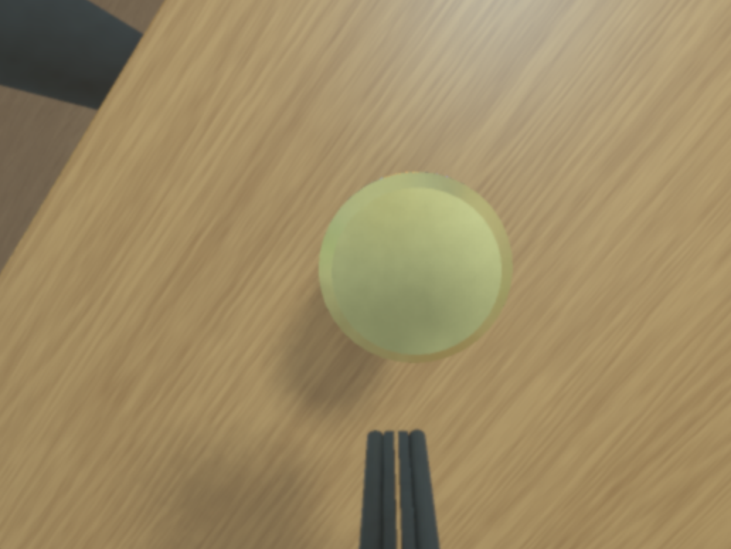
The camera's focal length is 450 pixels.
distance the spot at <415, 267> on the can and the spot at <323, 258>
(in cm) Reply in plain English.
Approximately 2.5 cm.
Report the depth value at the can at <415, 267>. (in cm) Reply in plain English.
Roughly 11.9 cm from the viewpoint.
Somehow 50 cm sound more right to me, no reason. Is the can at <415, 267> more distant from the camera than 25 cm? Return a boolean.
False
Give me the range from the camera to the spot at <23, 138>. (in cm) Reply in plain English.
I'd estimate 114.2 cm.
